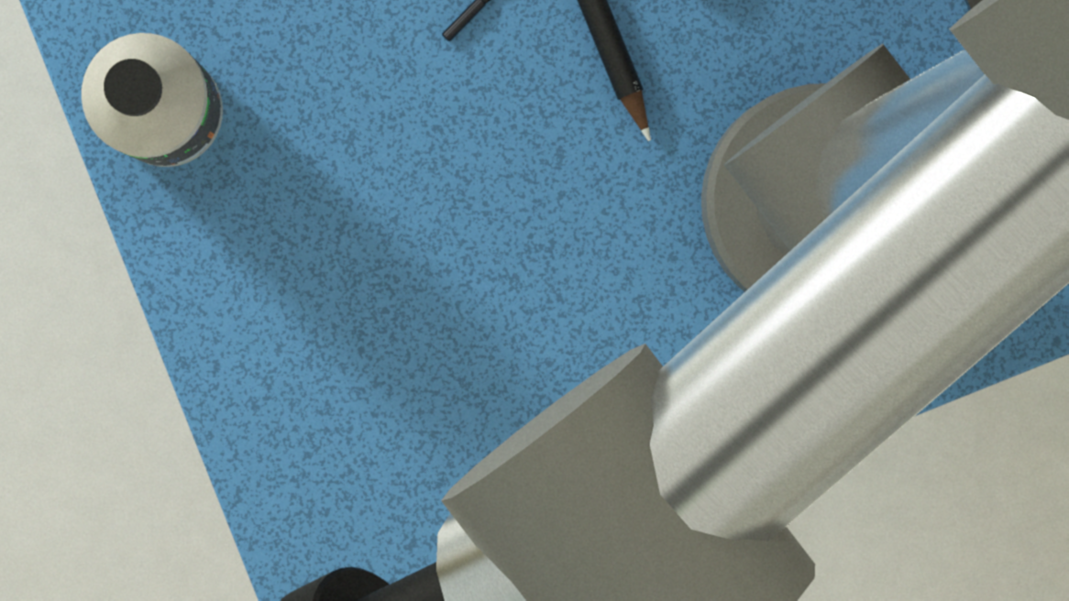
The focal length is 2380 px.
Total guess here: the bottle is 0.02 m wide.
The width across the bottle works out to 0.07 m.
